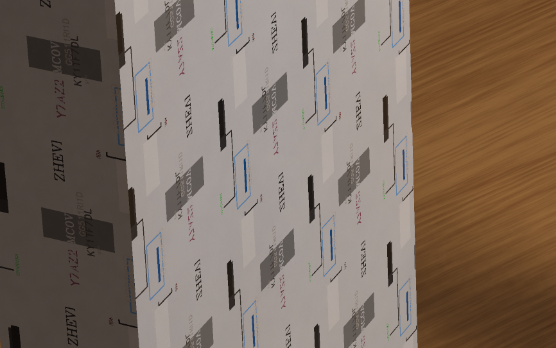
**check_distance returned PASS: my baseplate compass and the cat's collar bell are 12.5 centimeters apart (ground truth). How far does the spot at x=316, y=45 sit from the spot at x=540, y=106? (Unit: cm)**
42.4

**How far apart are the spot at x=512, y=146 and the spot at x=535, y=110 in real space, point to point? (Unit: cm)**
3.5

